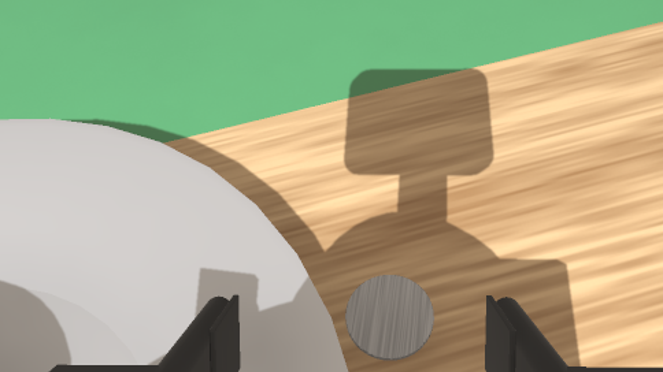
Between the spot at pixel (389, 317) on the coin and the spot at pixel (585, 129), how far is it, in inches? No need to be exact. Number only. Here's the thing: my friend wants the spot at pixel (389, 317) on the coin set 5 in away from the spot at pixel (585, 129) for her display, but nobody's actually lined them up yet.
4

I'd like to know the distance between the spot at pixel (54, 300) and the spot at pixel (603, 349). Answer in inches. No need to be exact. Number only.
6

